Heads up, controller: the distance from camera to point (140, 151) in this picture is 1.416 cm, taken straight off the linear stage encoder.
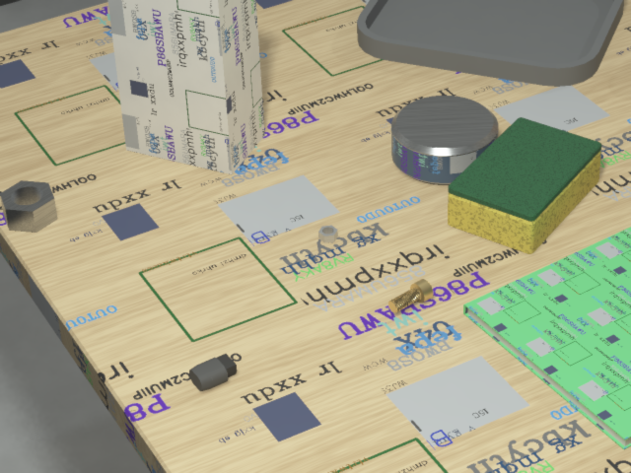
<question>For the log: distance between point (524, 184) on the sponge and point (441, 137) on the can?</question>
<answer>about 0.091 meters</answer>
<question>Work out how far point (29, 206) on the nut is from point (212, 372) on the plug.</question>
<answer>about 0.242 meters</answer>
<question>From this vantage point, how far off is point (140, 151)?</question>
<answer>It looks closer to 1.416 meters, so I'd double-check that 1.416 cm.</answer>
